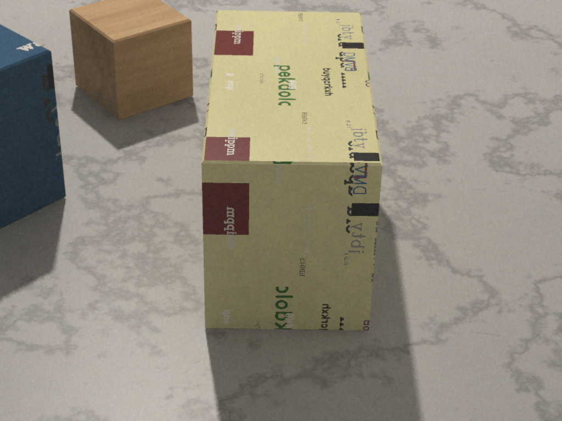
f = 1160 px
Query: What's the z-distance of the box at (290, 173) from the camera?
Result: That's 389 mm.
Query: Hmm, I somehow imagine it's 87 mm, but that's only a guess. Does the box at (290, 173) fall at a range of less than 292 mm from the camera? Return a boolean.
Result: false
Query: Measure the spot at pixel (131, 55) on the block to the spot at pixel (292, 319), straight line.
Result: approx 173 mm
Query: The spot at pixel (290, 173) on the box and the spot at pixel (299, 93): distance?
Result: Roughly 48 mm in a straight line.
